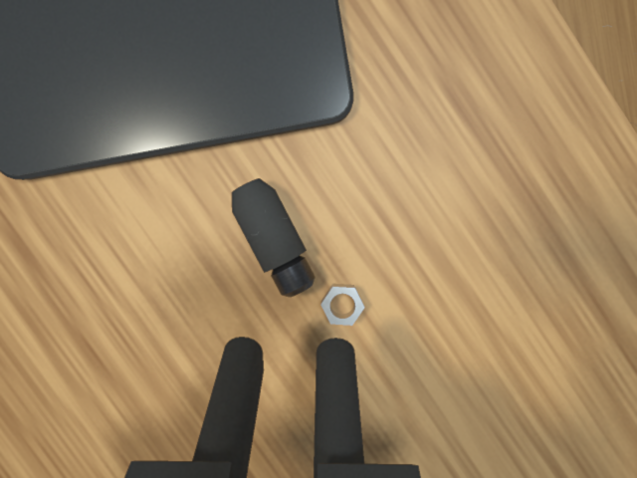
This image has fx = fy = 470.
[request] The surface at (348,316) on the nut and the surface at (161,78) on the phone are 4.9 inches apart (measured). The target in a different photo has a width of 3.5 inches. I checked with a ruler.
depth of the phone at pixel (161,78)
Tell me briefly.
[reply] The camera is 7.5 inches from the phone at pixel (161,78).
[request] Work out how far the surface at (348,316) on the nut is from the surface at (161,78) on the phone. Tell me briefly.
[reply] The answer is 4.9 inches.
